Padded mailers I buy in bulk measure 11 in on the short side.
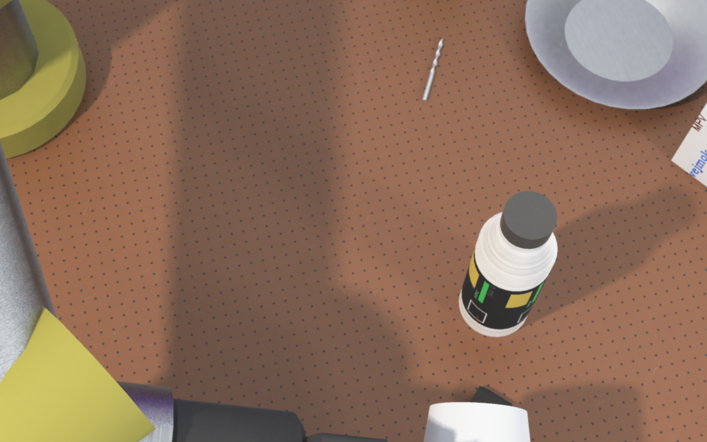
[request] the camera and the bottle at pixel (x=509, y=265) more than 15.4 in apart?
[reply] Yes
